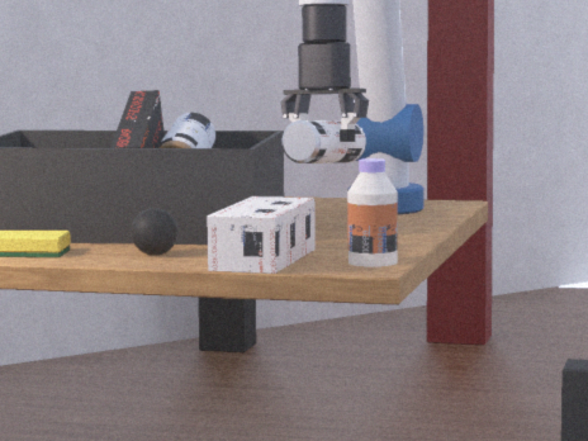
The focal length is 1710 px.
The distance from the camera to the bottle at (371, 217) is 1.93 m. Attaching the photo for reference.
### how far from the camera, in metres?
The depth is 1.93 m.

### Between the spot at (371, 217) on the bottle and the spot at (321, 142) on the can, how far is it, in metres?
I get 0.17 m.

